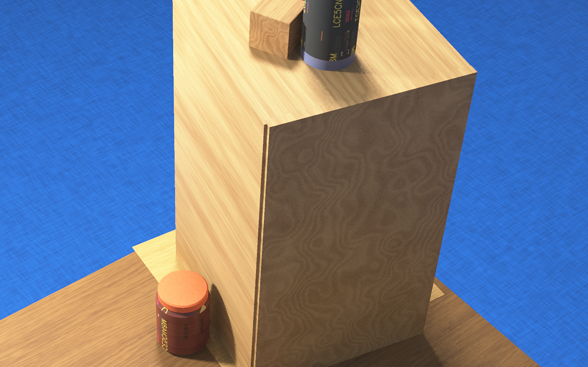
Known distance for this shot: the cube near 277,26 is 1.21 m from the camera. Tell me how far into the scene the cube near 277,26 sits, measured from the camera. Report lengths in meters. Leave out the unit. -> 1.21
